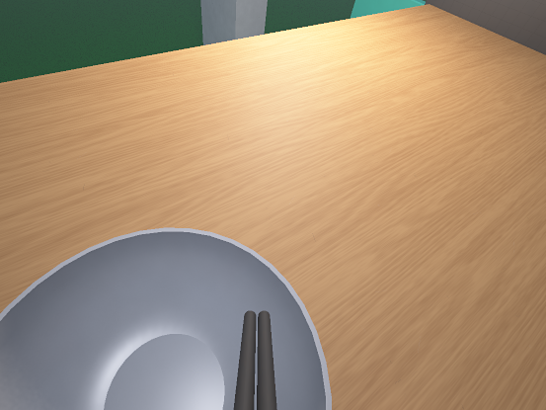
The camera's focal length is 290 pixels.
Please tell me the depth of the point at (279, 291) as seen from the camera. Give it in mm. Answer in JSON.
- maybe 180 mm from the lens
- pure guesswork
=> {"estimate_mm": 192}
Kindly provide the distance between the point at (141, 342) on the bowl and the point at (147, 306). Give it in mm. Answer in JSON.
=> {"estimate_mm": 23}
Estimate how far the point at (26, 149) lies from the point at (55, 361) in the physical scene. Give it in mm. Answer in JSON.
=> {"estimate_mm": 231}
